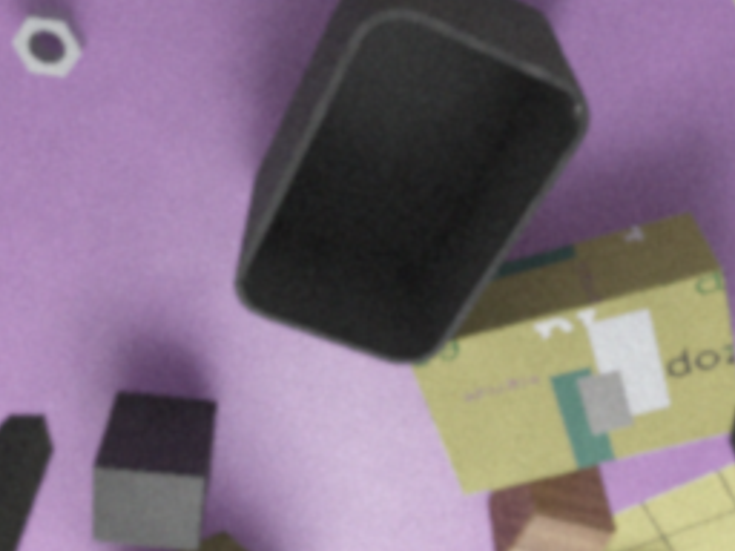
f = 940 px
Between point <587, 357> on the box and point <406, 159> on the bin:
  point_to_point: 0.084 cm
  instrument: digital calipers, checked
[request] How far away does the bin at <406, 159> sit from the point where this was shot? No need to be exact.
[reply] around 28 cm
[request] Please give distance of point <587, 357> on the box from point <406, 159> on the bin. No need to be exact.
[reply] About 8 cm, going by the photo. Is 0.084 cm a typo?
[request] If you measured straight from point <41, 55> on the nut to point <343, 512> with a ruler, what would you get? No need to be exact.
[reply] around 21 cm
